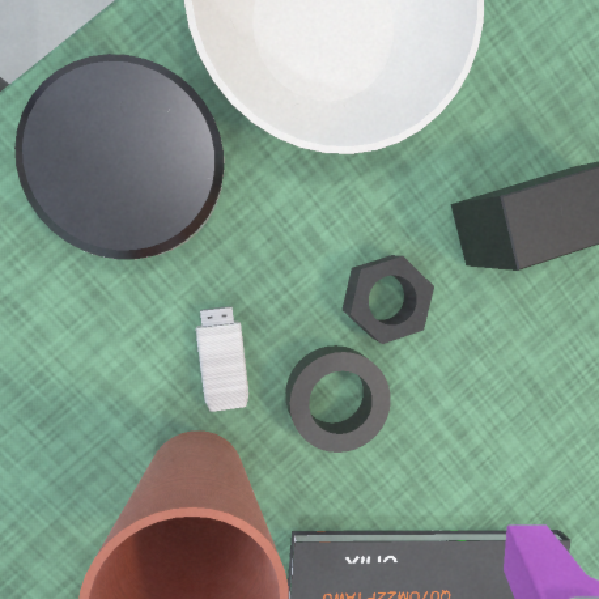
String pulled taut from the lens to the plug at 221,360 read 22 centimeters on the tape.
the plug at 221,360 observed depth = 22 centimeters
